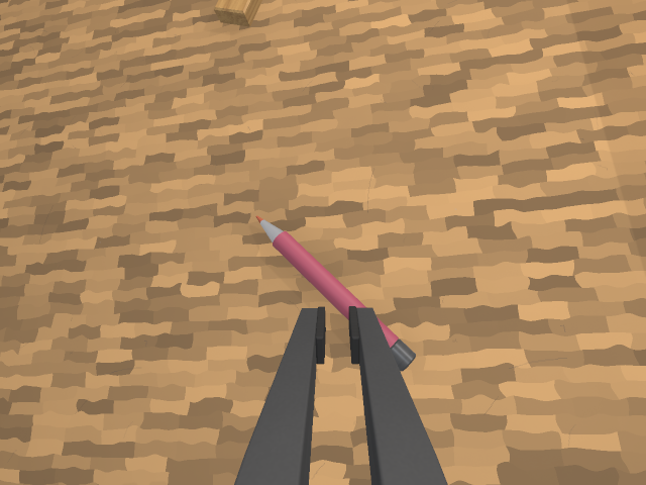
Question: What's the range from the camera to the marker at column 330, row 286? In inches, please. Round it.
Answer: about 9 inches

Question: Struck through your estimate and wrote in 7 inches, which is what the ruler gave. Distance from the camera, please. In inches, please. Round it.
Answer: 7 inches

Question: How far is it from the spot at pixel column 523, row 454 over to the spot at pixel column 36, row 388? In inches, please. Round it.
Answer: about 11 inches

